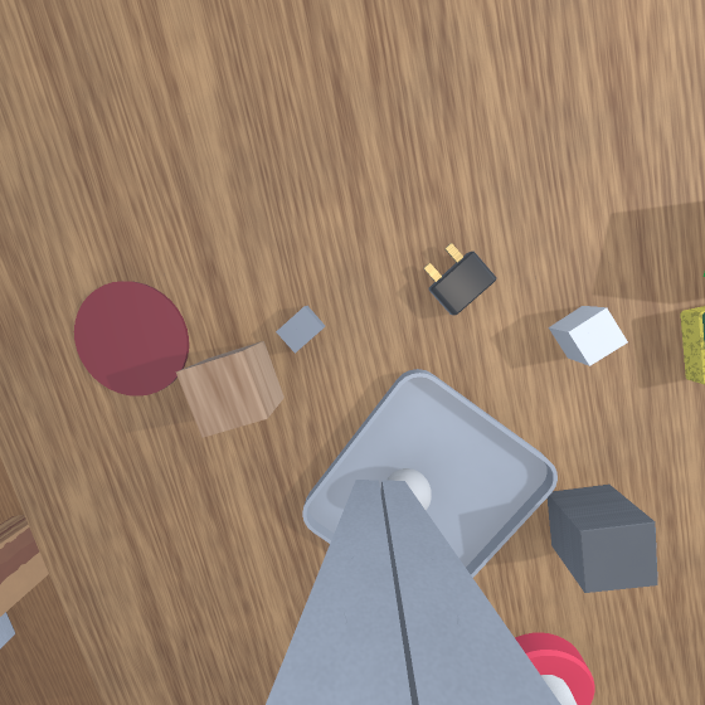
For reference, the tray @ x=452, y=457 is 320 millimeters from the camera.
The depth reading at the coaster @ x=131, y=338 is 315 millimeters.
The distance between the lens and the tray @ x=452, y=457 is 320 millimeters.
